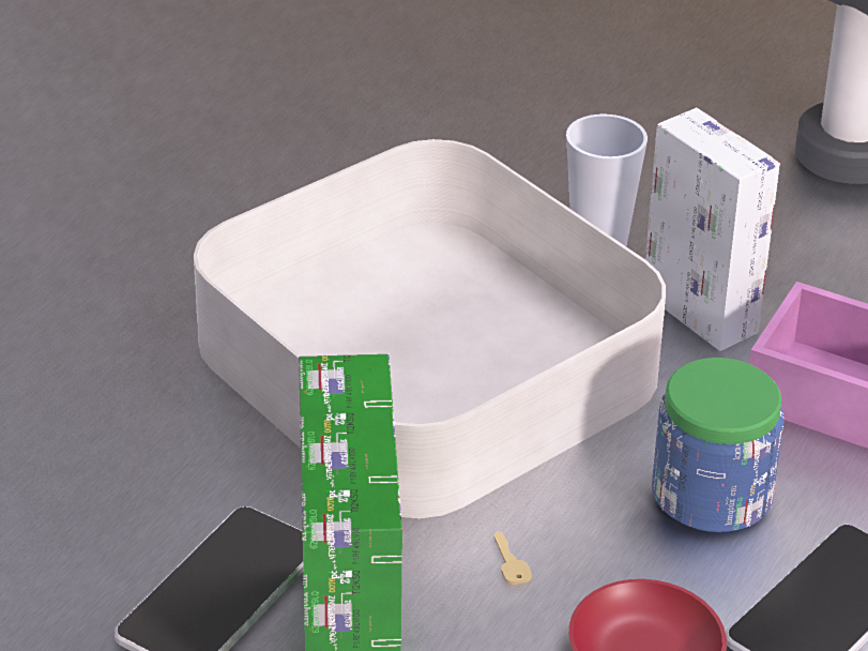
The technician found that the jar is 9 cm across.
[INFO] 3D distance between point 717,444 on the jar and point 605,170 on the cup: 34 cm
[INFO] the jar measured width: 9 cm
